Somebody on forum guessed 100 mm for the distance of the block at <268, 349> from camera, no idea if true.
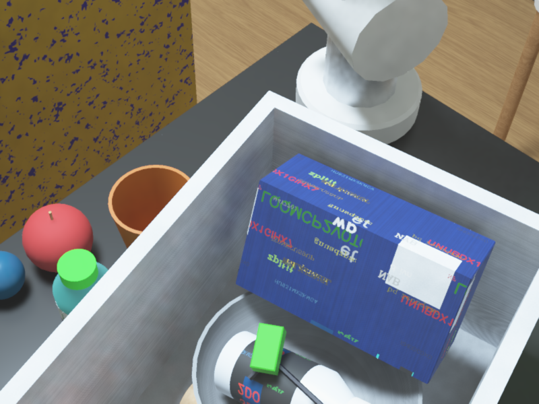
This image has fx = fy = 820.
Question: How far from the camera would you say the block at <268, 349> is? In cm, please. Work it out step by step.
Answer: Physical size ≈ 2.0 cm
Opposite edges: (254, 346), (281, 351)
Size in the image = sqrt((281 - 254)^2 + (351 - 346)^2) = 27 px
Distance = focal length * physical size / size in the image = 820 * 2.0 / 27 = 60.7 cm
